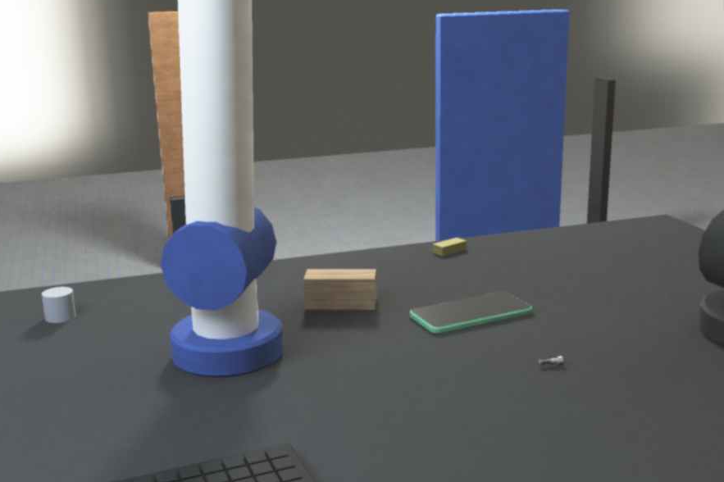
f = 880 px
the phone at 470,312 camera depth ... 108.3 cm
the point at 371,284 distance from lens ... 111.2 cm
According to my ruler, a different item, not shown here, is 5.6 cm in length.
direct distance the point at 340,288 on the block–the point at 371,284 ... 4 cm
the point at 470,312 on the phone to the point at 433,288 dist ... 11.5 cm
